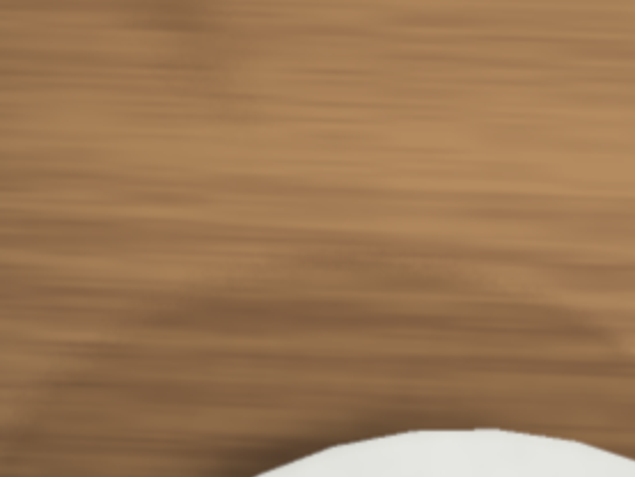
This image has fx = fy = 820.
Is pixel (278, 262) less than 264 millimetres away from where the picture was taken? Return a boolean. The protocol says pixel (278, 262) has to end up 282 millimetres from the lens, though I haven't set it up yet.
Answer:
True.
